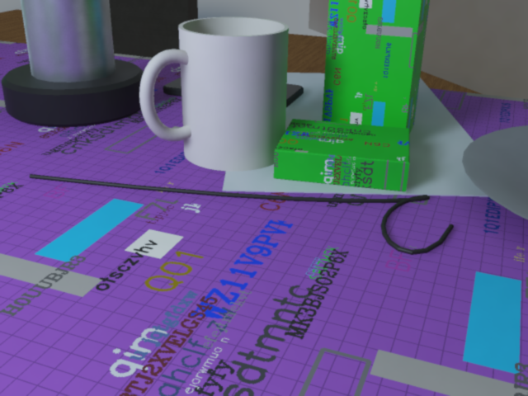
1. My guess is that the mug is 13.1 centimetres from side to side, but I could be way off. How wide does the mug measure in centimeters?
Around 10.9 centimetres across.
